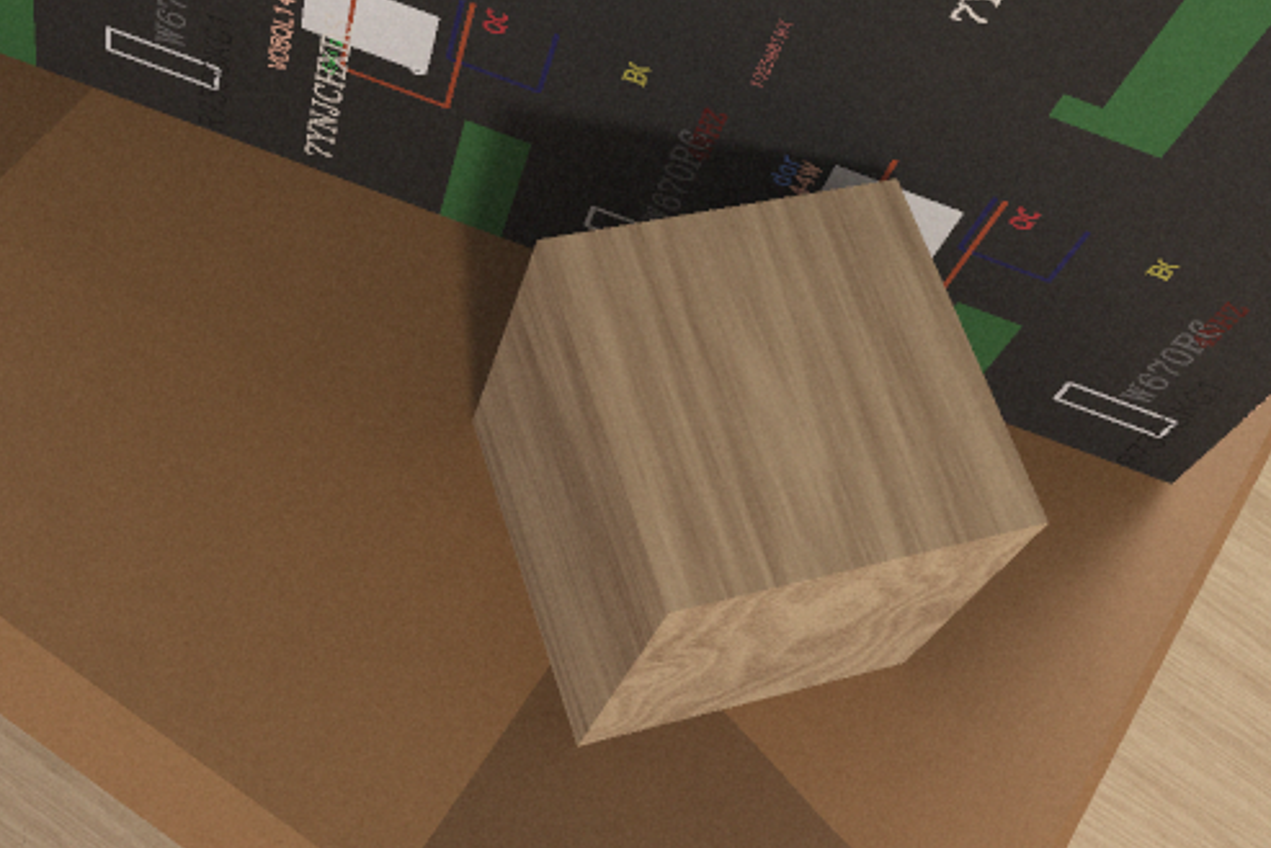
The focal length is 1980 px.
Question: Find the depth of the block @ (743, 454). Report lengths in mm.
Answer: 190 millimeters.

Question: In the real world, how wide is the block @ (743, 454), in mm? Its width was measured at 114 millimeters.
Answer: 114 millimeters.

